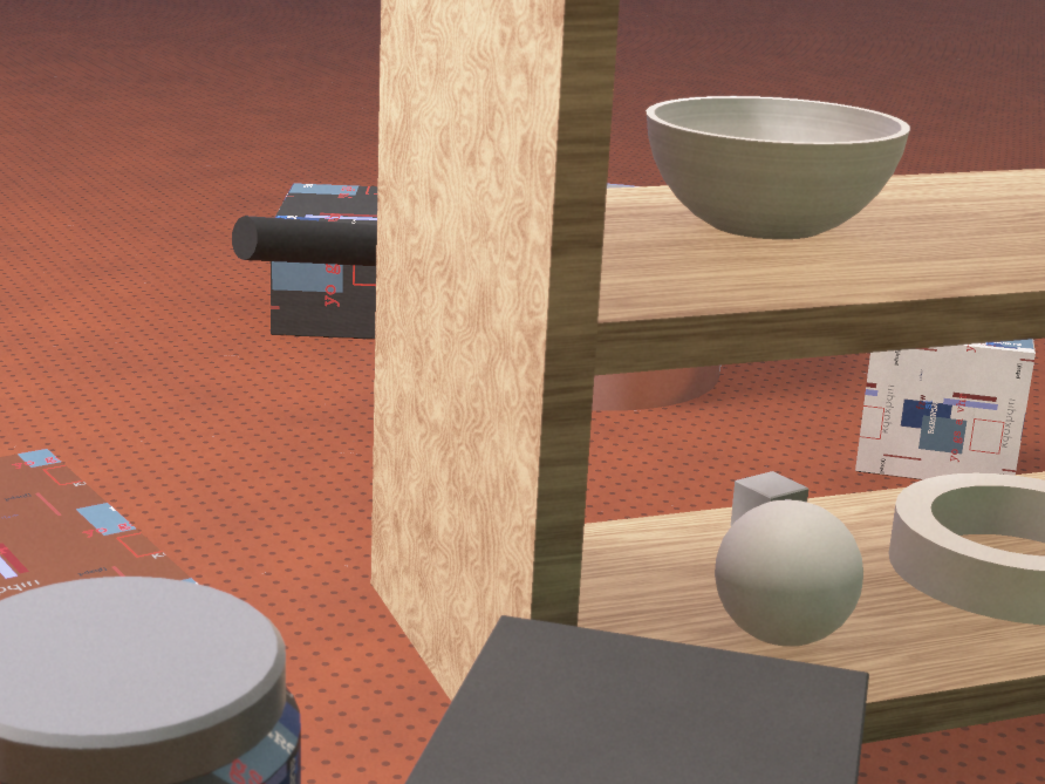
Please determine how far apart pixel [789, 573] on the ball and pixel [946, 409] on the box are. 0.271 meters.
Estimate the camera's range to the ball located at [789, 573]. 0.63 meters.
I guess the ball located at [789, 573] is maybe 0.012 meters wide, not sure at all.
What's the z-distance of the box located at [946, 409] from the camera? 0.861 meters.
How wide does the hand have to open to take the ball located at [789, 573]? 0.055 meters.
